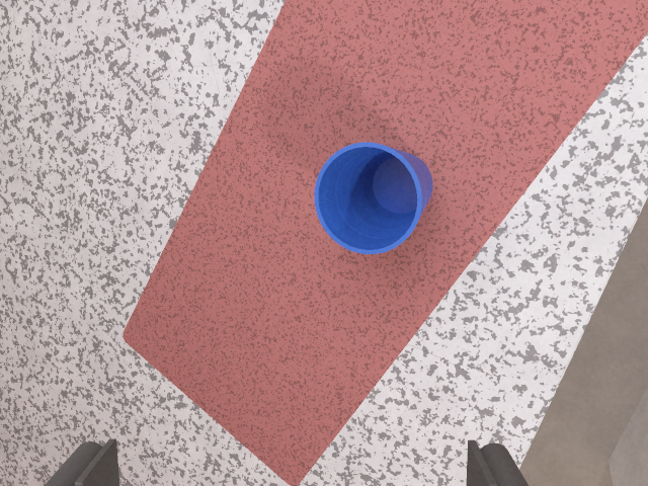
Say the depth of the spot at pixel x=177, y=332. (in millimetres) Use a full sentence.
The spot at pixel x=177, y=332 sits 565 millimetres from the camera.
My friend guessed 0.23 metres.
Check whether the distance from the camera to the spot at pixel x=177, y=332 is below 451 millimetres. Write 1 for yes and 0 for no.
0
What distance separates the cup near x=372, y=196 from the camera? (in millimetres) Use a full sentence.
In camera coordinates, the cup near x=372, y=196 has a depth of 445 millimetres.
